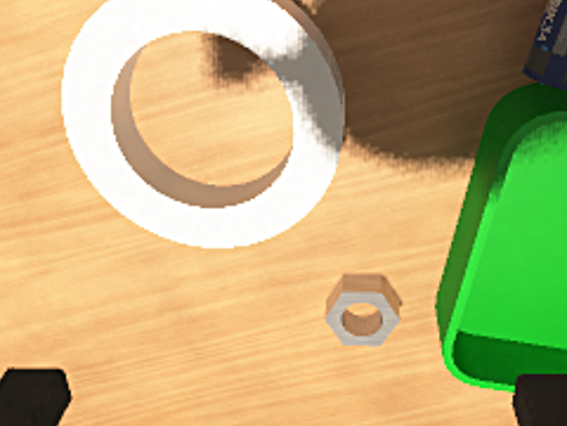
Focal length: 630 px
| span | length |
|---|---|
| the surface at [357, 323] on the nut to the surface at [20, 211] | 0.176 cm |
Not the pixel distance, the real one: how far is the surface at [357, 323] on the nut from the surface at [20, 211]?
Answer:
0.176 cm can't be right. It looks like about 0.176 m.
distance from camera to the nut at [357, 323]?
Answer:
0.32 m
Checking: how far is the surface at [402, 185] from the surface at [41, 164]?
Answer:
0.17 m
